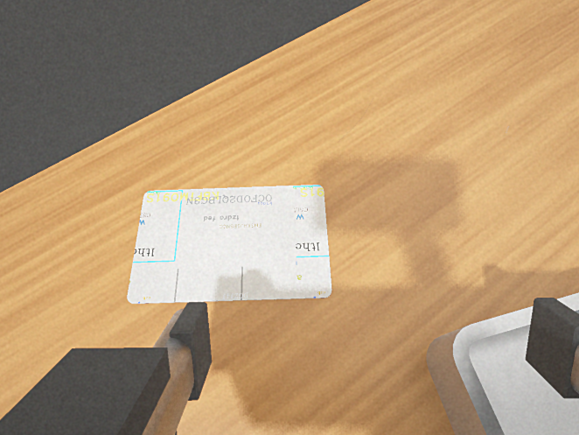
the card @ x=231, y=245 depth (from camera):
161 millimeters.
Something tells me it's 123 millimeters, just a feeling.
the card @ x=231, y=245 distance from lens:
161 millimeters.
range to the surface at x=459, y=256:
158 millimeters.
